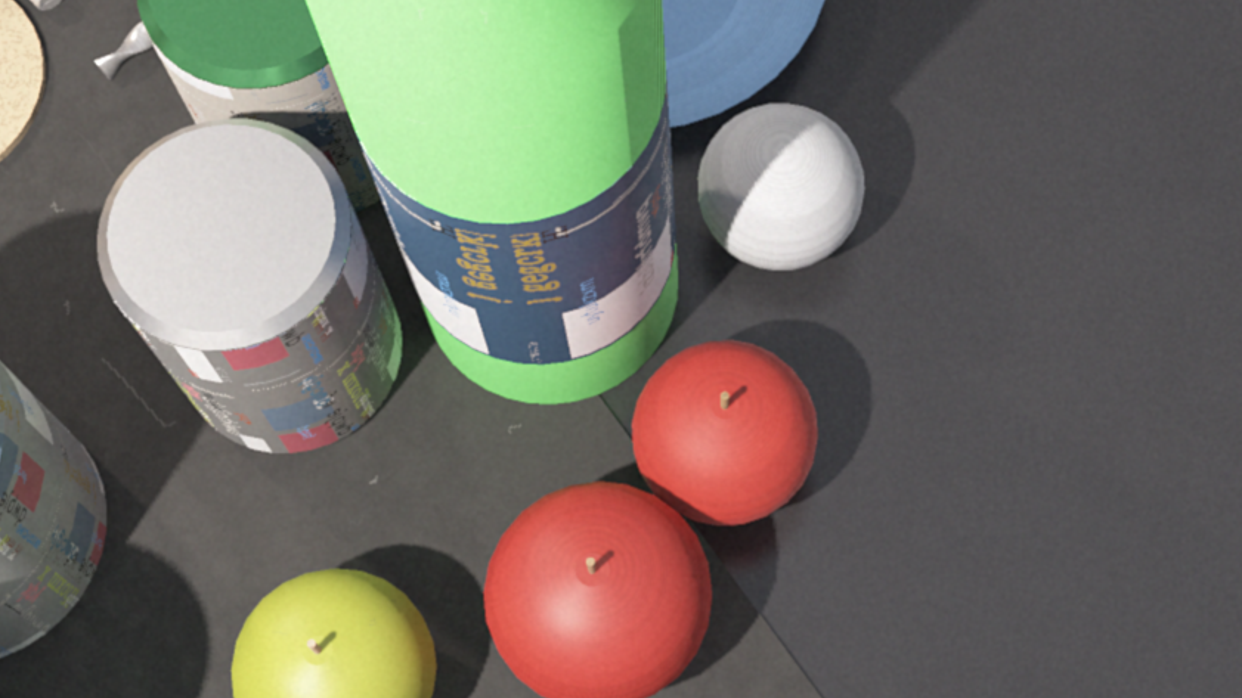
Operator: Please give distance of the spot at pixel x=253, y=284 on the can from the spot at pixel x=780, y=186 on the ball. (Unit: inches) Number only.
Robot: 6.9
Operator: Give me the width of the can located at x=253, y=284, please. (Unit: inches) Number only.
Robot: 2.8
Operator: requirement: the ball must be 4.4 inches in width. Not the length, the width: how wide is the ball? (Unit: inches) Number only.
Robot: 2.1
